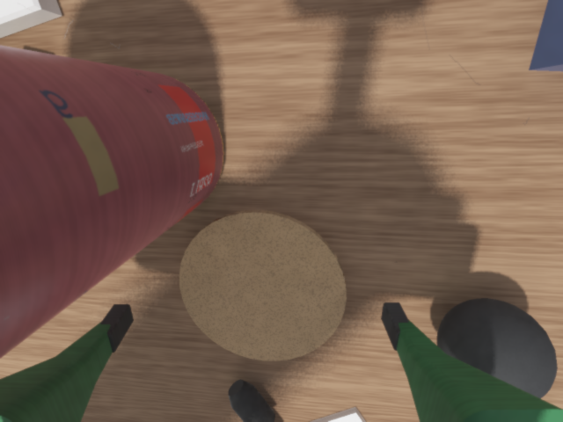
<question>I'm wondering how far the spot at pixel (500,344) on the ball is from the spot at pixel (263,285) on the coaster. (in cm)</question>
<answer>10.3</answer>
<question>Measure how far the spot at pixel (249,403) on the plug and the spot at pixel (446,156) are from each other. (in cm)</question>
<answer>16.4</answer>
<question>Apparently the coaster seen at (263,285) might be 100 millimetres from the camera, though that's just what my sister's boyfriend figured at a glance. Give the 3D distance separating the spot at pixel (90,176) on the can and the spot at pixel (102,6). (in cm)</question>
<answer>11.5</answer>
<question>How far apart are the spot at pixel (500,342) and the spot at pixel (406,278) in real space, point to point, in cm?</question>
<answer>4.5</answer>
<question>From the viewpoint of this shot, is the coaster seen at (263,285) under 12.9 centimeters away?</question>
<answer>nope</answer>
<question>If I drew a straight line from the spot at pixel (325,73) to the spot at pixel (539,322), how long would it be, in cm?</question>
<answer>15.4</answer>
